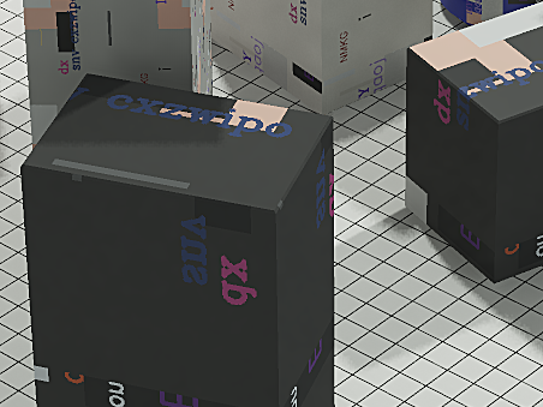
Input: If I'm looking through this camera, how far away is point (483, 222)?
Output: 1.42 m
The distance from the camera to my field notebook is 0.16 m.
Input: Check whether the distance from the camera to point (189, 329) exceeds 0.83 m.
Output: yes
